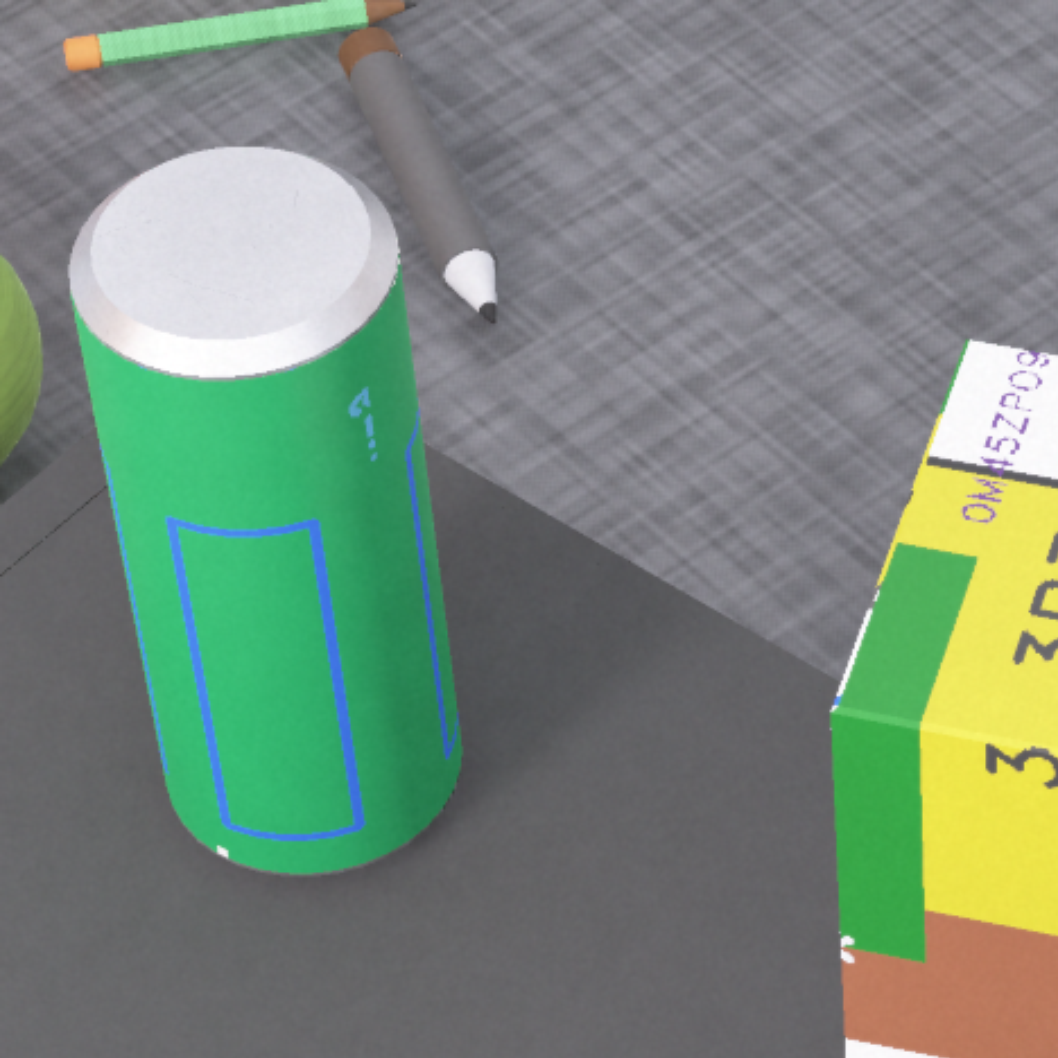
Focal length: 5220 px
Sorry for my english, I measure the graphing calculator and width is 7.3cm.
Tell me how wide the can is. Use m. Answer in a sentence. It measures about 0.052 m.
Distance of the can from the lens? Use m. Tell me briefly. Around 0.852 m.
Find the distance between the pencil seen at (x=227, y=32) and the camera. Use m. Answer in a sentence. I'd estimate 1.407 m.
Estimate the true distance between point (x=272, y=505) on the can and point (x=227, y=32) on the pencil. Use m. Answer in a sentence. That's roughly 0.584 m.
